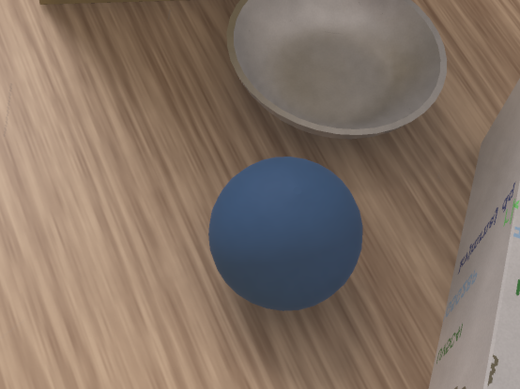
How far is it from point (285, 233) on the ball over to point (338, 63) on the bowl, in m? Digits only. 0.139
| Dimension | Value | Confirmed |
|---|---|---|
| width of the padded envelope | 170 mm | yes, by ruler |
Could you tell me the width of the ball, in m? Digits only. 0.054
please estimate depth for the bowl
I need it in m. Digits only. 0.351
